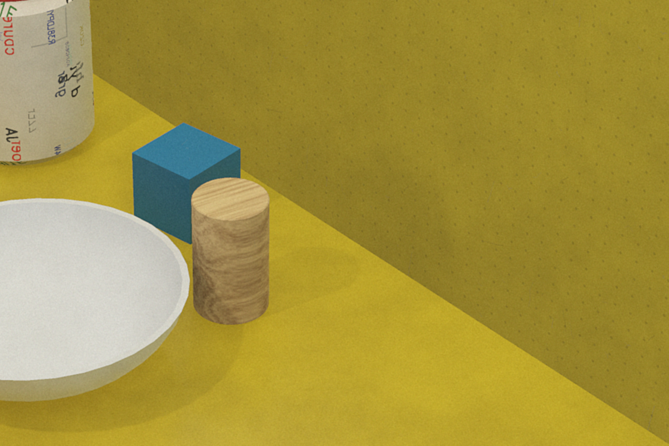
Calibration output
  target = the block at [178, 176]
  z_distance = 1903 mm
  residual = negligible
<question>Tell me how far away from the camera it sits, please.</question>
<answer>1903 mm</answer>
